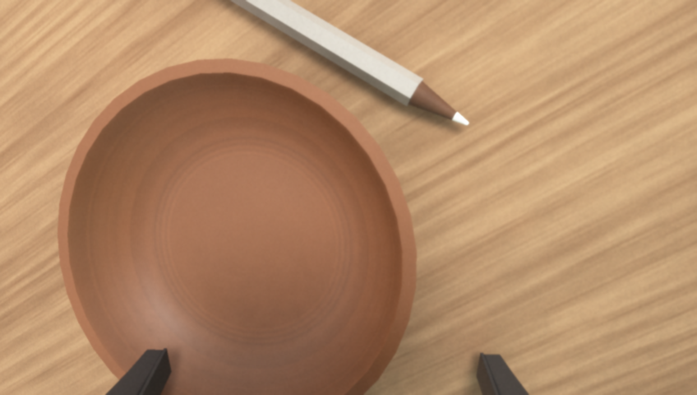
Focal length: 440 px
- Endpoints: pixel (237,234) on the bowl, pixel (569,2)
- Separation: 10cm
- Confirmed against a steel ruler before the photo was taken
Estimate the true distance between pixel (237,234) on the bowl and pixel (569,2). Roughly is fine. 10cm
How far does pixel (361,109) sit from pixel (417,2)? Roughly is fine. 3cm
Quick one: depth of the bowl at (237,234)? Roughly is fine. 12cm
